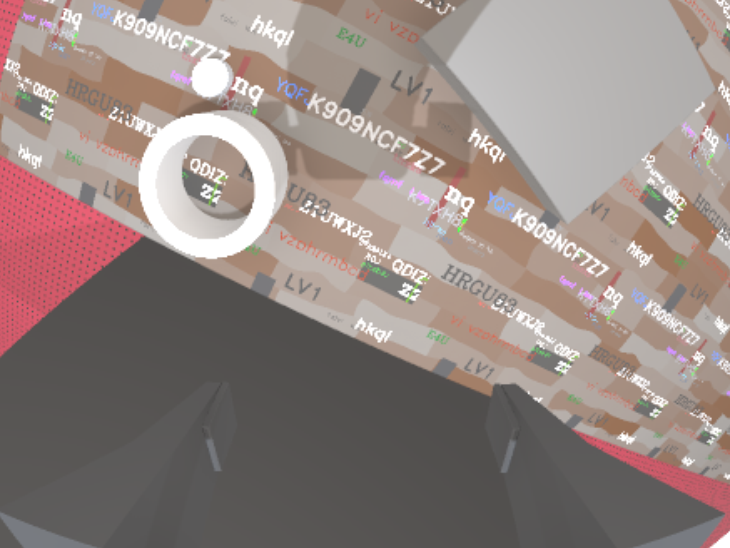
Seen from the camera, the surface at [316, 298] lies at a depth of 36.5 cm.
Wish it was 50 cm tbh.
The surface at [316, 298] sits 36.5 cm from the camera.
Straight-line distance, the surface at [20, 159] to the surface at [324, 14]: 31.7 cm.
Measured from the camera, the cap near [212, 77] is 27.7 cm away.
